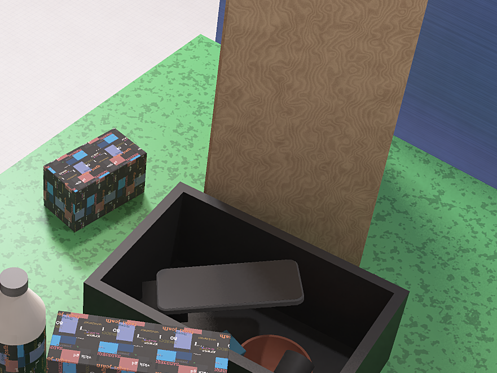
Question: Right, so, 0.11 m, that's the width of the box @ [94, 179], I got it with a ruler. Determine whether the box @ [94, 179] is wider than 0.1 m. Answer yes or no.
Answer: Yes.

